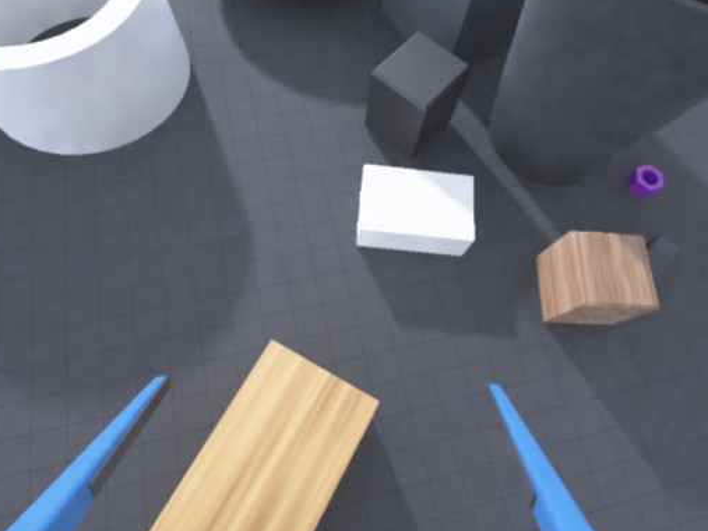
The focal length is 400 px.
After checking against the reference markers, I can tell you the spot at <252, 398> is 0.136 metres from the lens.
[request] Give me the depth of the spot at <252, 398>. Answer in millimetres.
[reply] 136mm.
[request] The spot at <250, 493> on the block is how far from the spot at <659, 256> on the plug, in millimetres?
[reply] Straight line: 238mm.
